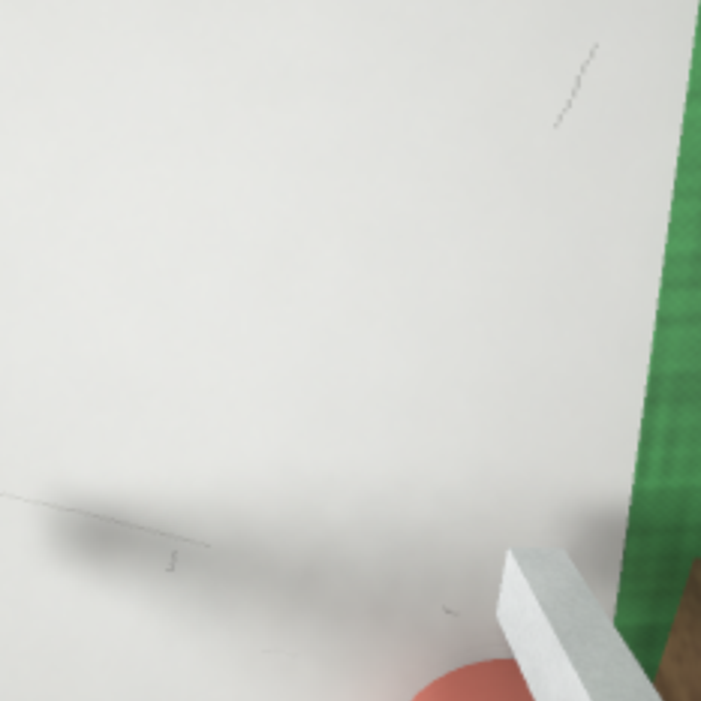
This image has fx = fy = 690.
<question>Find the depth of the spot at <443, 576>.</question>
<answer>15.1 cm</answer>
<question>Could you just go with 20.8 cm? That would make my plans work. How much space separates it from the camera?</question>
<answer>15.1 cm</answer>
